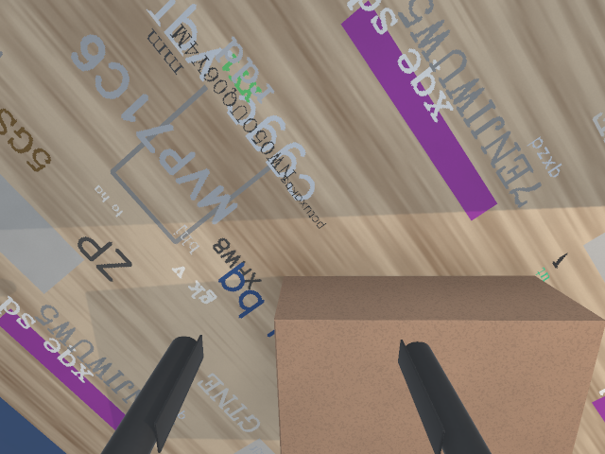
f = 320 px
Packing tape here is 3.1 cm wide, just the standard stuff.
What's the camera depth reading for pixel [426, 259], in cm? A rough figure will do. 20
